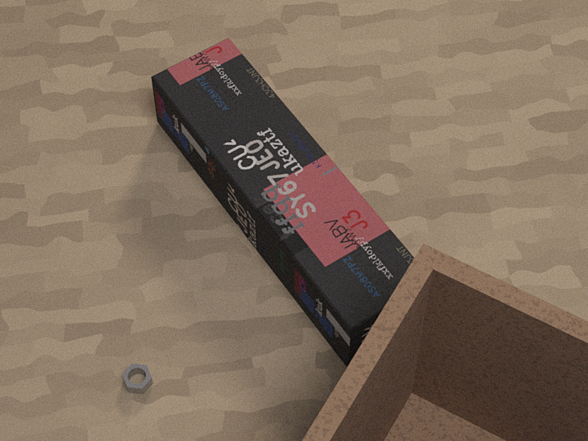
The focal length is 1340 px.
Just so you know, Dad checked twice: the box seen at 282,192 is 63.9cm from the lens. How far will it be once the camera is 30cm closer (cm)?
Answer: 33.9cm.
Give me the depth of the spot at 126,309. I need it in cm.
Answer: Roughly 64.9cm.
